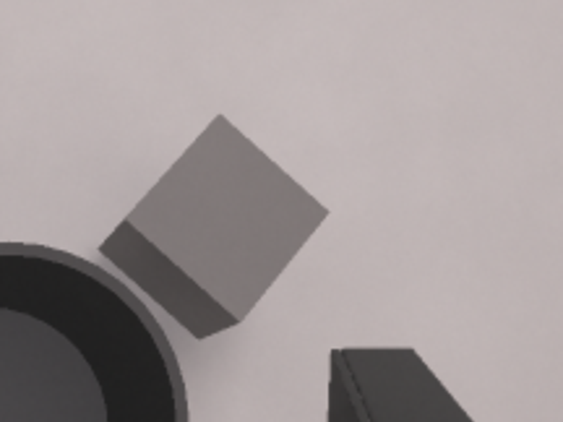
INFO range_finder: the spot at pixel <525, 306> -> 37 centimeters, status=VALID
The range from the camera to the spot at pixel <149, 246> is 28.5 centimeters.
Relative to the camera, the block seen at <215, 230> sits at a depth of 28.9 centimeters.
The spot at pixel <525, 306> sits 37 centimeters from the camera.
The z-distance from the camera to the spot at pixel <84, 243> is 32 centimeters.
